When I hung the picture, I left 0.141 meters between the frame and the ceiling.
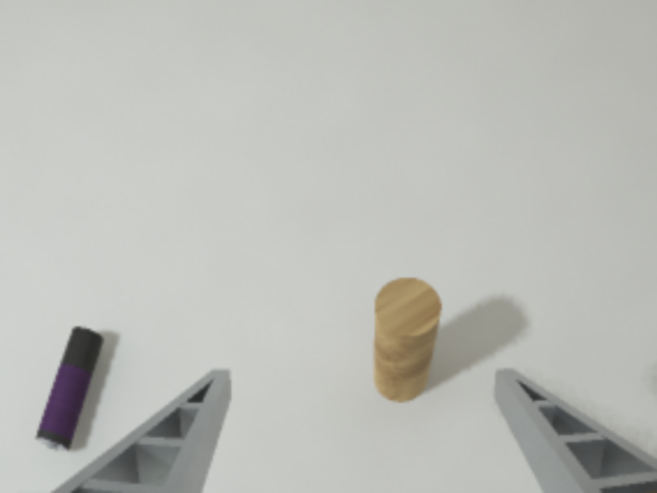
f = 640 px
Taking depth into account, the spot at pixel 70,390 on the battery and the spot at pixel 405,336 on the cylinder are 0.134 meters apart.
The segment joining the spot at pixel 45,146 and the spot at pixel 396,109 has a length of 0.194 meters.
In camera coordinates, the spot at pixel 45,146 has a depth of 0.33 meters.
